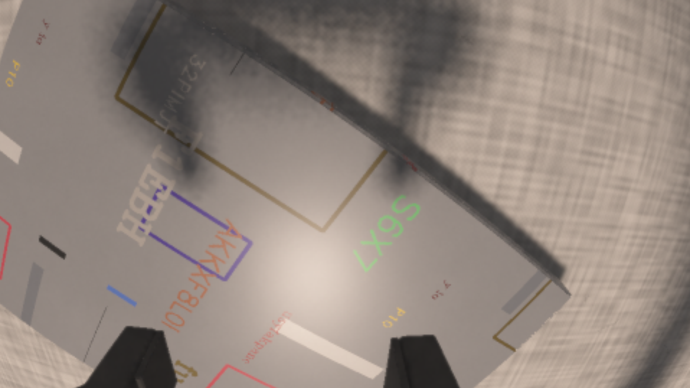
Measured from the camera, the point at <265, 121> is 119 mm away.
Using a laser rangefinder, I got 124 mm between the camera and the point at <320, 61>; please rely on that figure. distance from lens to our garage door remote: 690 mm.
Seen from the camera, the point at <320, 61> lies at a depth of 124 mm.
